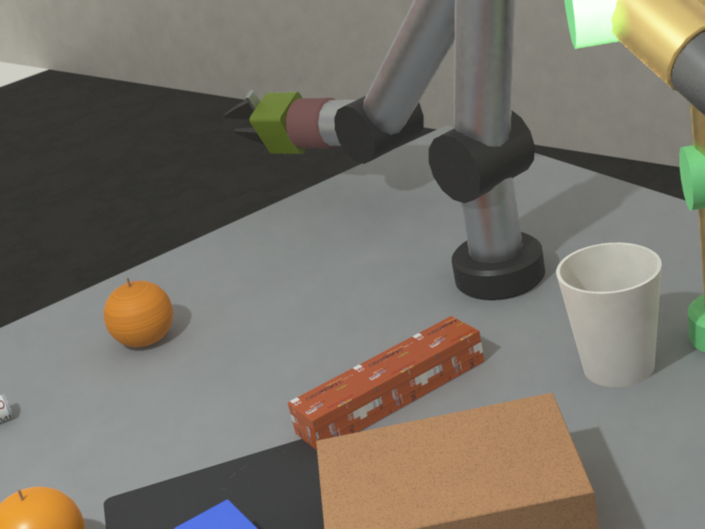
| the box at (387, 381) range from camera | 110.9 centimeters |
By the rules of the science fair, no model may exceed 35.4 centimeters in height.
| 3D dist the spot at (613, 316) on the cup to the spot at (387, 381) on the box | 20.9 centimeters |
